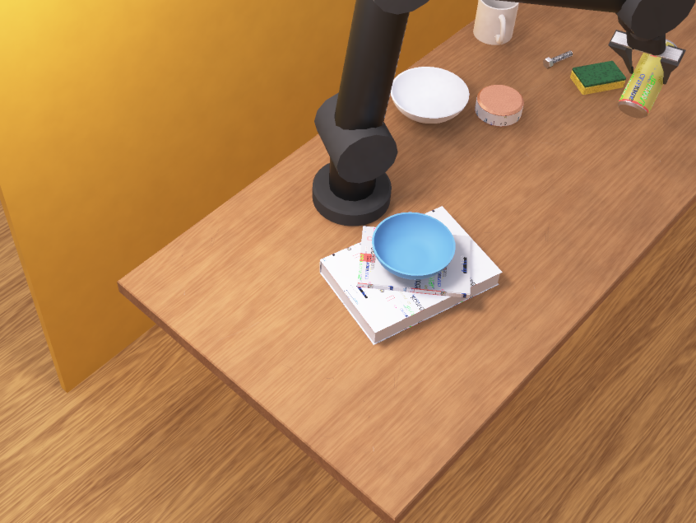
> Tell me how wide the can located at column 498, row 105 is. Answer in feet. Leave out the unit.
0.3
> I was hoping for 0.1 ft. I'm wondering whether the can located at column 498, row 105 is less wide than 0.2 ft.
no
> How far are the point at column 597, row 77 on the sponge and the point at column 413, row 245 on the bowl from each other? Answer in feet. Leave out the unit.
1.9
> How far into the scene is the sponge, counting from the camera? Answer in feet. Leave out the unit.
5.9
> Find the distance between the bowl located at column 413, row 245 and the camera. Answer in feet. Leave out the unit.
4.9
